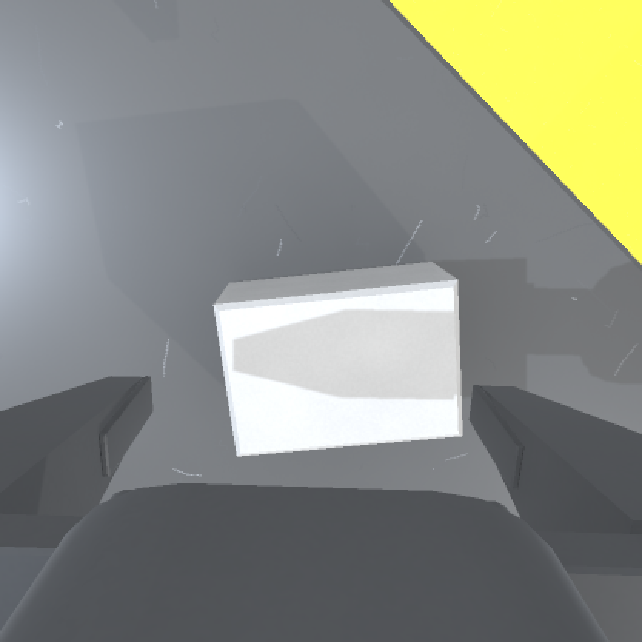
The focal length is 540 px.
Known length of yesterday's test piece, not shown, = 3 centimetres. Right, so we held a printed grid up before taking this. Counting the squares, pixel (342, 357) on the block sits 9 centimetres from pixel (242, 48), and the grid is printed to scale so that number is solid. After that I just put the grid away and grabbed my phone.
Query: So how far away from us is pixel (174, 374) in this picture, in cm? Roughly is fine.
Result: 17 centimetres
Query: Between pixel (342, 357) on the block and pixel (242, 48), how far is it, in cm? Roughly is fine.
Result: 9 centimetres
